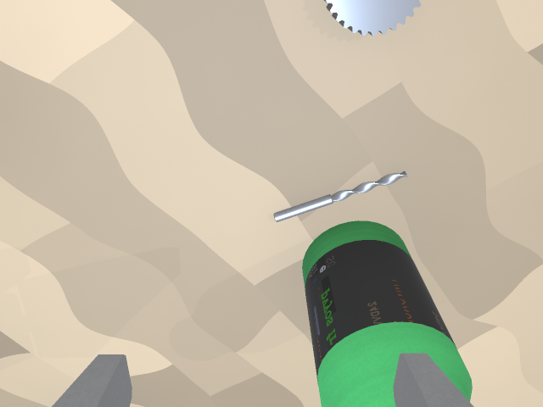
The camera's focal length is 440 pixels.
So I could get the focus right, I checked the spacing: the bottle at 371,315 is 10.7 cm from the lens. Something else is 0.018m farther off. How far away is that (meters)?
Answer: That would be 0.125m.
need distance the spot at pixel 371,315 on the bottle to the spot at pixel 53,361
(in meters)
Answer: 0.13m
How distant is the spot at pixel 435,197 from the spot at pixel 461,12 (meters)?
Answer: It comes to 0.054m.
